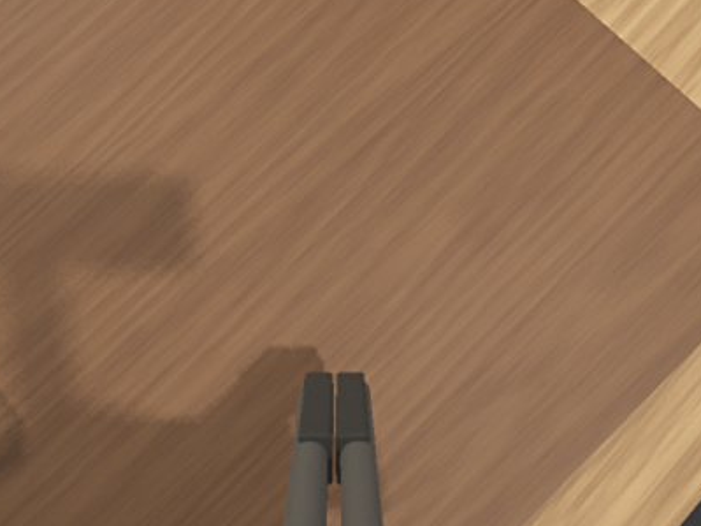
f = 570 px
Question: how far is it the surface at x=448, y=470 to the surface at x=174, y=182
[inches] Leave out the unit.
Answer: 4.8

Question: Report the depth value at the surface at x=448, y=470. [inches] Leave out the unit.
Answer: 6.6

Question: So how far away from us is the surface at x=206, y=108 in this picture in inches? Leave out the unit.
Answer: 7.3

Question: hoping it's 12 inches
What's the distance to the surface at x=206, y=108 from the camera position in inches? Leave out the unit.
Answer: 7.3

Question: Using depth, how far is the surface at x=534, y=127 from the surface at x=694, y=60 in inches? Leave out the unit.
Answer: 2.2

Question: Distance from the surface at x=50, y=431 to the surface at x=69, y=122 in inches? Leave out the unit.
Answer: 3.9

